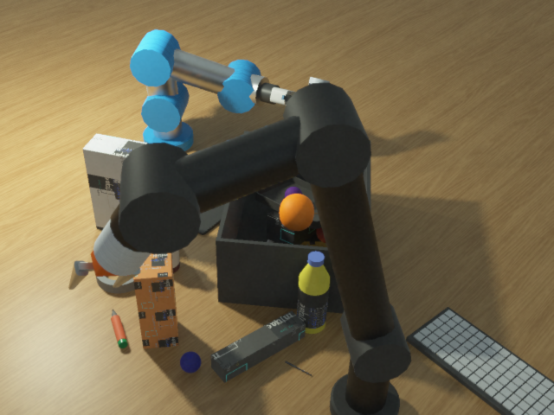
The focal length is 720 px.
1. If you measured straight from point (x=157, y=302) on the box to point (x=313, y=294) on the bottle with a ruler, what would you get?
Around 1 ft.
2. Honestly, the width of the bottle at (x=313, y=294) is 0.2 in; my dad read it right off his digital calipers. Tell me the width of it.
About 0.2 ft, going by the photo. Is 0.2 in a typo?
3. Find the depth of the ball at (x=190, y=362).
Around 4.3 ft.
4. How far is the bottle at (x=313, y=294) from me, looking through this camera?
Around 4.5 ft.
